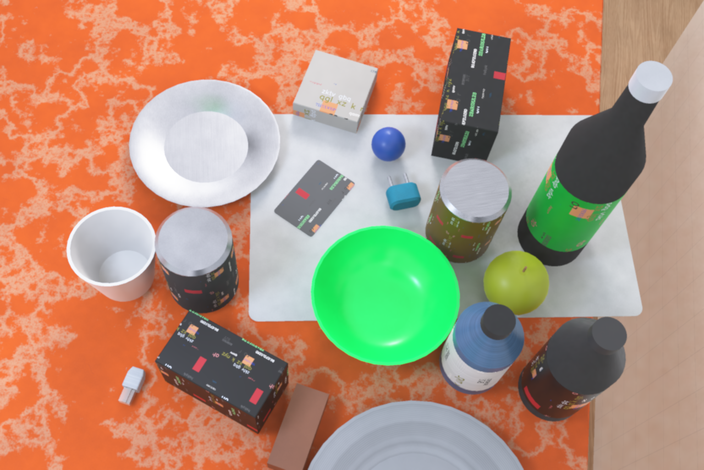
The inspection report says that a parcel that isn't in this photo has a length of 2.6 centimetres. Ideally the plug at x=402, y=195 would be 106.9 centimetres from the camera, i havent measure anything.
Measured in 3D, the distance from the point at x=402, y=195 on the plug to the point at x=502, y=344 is 23.6 centimetres.
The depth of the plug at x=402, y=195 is 92.1 centimetres.
